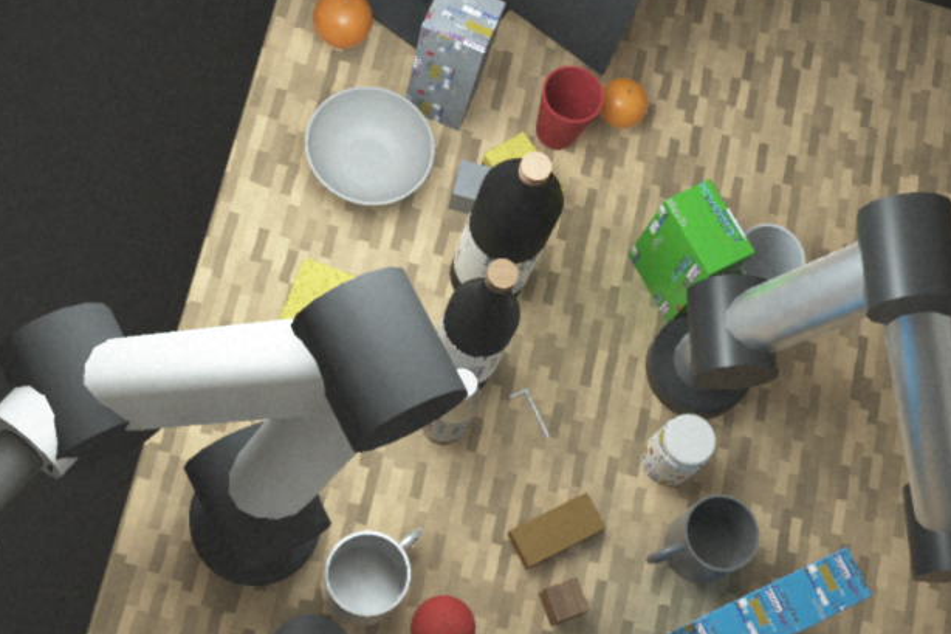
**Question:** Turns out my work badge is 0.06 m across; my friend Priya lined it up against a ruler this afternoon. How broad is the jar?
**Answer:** 0.06 m

